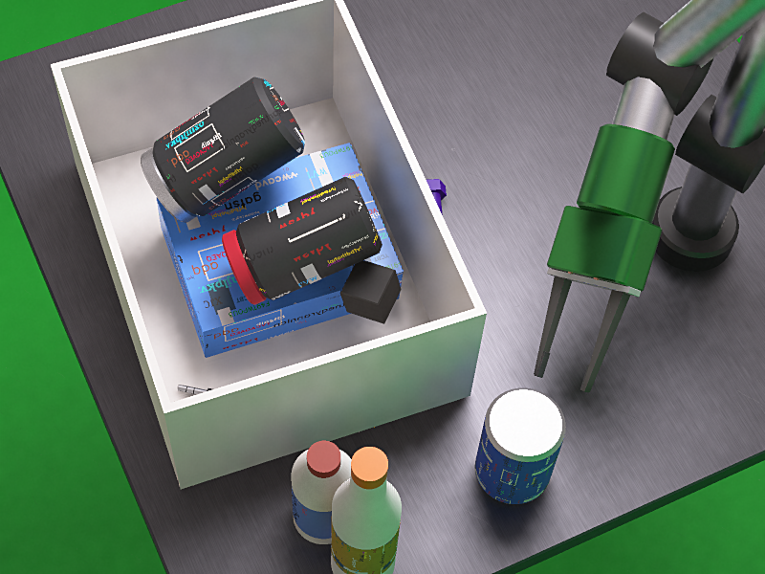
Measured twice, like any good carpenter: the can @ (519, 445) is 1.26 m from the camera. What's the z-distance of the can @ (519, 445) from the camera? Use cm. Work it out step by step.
Depth ≈ 126.0 cm (from the question)
So the depth is 126.0 cm.
